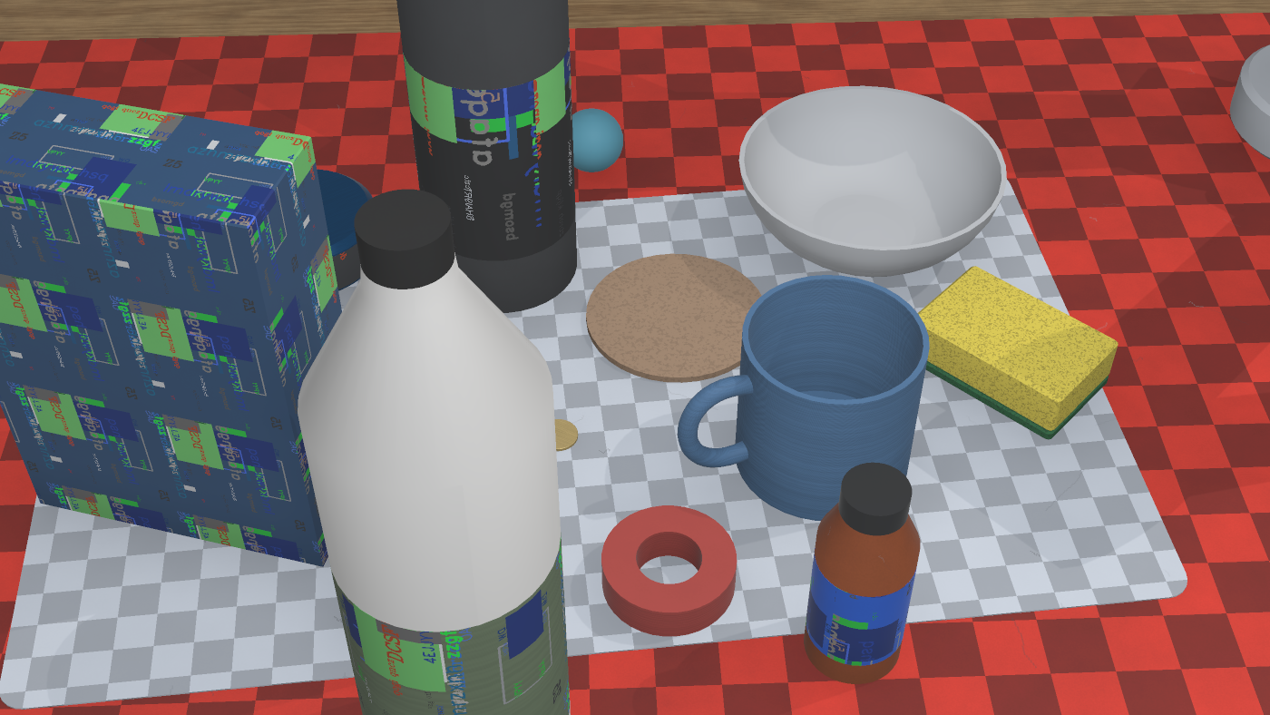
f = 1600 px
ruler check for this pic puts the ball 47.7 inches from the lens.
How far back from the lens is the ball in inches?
47.7 inches.

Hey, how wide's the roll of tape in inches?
3.1 inches.

